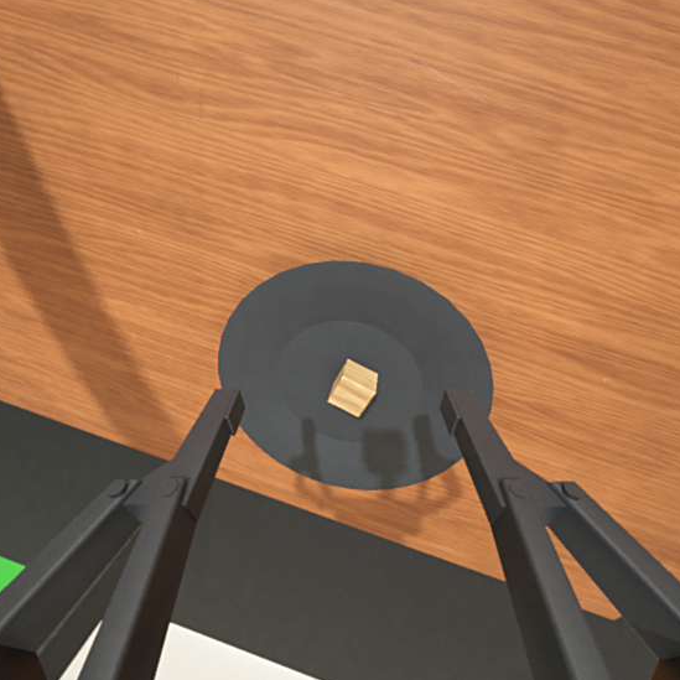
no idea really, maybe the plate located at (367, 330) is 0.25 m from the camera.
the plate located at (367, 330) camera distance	0.2 m
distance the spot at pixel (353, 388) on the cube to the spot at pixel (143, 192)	0.2 m
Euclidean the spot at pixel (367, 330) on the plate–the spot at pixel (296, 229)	0.08 m
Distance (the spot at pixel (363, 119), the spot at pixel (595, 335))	0.19 m
